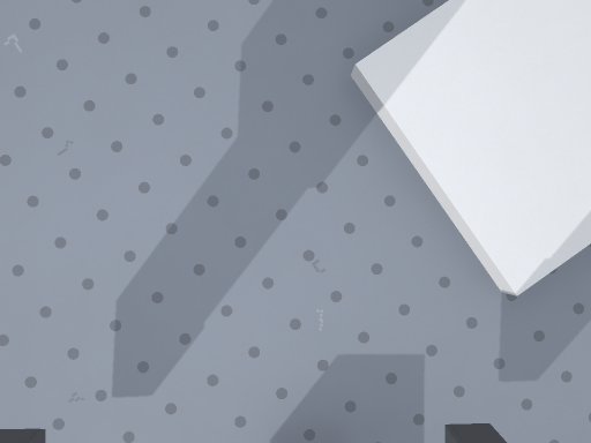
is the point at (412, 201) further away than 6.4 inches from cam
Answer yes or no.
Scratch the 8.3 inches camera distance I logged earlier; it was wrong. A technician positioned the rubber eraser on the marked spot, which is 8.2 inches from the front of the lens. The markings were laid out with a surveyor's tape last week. No.
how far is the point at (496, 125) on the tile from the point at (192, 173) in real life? 2.9 inches.
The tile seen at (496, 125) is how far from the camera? 4.6 inches.
